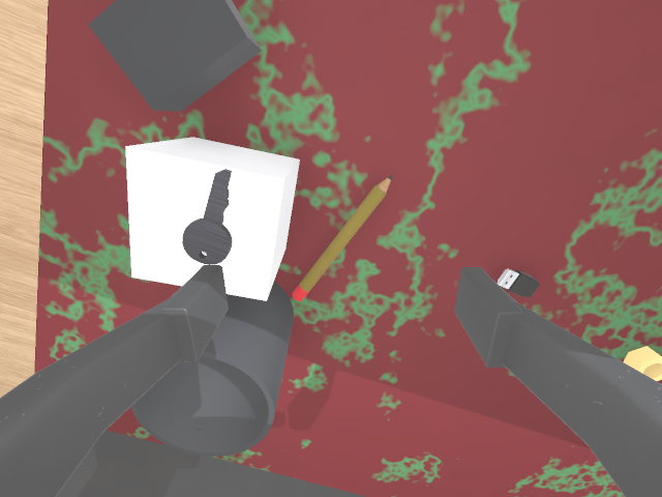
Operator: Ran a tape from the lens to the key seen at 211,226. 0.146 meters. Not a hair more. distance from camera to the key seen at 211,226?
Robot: 0.146 meters
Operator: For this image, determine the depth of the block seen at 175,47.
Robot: Approximately 0.155 meters
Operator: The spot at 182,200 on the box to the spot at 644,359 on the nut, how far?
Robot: Approximately 0.363 meters
